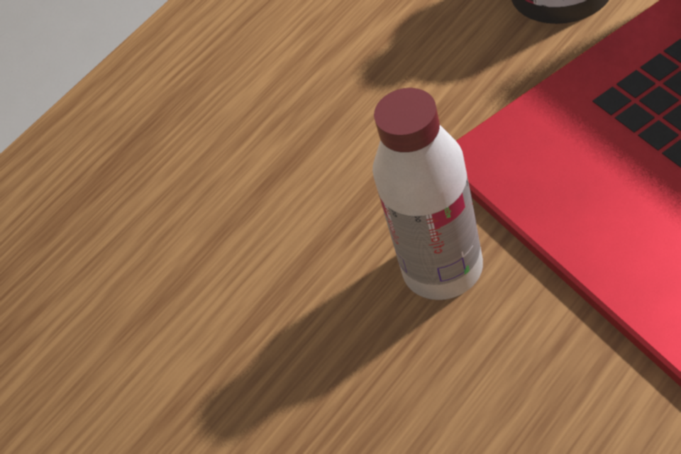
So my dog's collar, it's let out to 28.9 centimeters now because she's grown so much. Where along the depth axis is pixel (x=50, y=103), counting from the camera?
195.4 centimeters
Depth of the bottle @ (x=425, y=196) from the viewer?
54.7 centimeters
